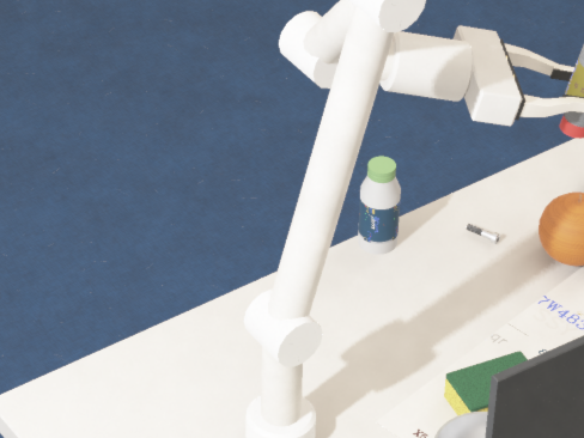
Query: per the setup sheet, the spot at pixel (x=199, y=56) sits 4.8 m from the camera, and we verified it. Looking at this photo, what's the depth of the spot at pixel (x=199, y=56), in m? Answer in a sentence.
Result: The camera is separated from the spot at pixel (x=199, y=56) by 4.8 m.
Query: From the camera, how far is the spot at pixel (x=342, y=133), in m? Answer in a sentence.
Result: The camera sees the spot at pixel (x=342, y=133) at a depth of 2.71 m.
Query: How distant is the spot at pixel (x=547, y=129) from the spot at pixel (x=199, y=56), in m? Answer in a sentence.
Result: The distance from the spot at pixel (x=199, y=56) to the spot at pixel (x=547, y=129) is 0.7 m.
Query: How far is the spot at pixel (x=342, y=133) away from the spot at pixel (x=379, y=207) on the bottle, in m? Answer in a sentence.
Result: Taking depth into account, the spot at pixel (x=379, y=207) on the bottle and the spot at pixel (x=342, y=133) are 0.5 m apart.
